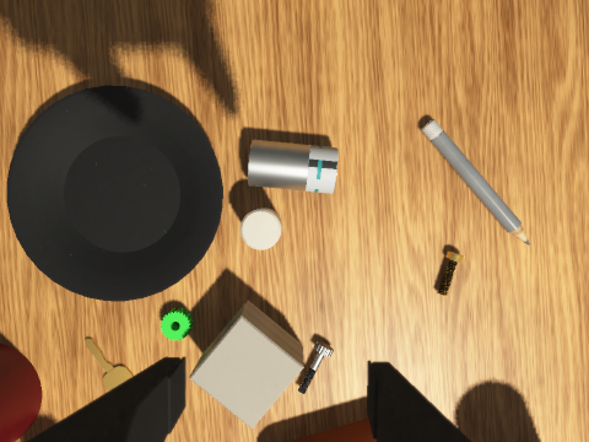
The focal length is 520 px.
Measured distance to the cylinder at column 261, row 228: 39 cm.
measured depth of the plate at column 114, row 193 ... 43.4 cm
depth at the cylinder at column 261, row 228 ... 39 cm
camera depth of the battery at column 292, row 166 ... 40.1 cm
